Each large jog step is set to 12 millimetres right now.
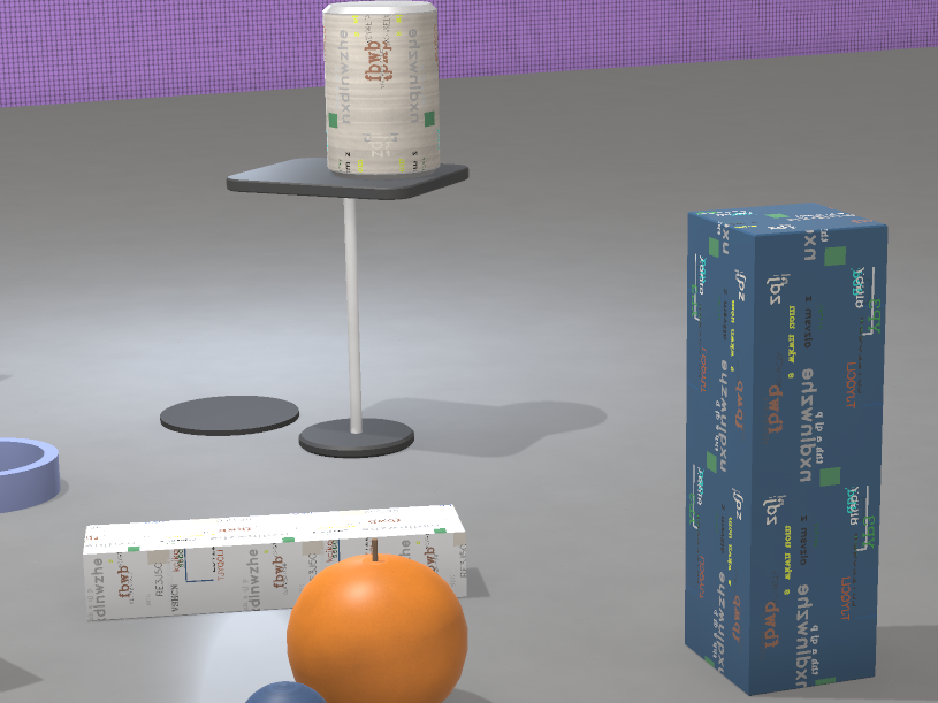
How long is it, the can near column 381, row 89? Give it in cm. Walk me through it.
Distance from the camera ~ 133.9 cm
Edges: (379, 2), (385, 179)
Span in pixels = sqrt((385 - 379)**2 + (179 - 2)**2) = 177 px
Focal length ~ 2100 px
Actual span = distance from the camera * span in pixels / focal length = 133.9 * 177 / 2100 = 11.3 cm
